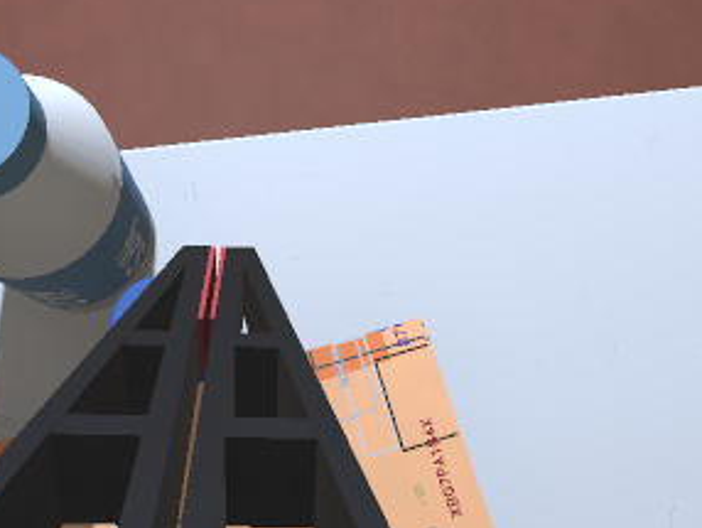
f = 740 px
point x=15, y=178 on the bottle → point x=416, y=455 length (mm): 143
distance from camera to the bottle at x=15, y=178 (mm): 146
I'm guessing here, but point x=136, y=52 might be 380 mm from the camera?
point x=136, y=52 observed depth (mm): 1028
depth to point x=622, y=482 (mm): 260
